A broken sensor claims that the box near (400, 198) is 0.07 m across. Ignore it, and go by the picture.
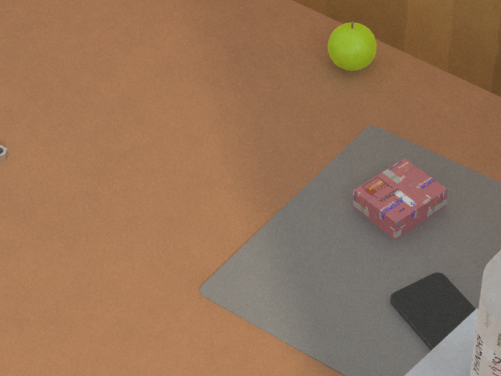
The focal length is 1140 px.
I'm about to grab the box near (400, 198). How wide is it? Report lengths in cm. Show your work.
Distance from the camera ≈ 132.8 cm
Edges: (368, 218), (430, 177)
Size in pixels = √((430 - 368)² + (218 - 177)²) = 74 px
Actual size = distance from the camera · size in pixels / focal length = 132.8 · 74 / 1140 = 8.6 cm
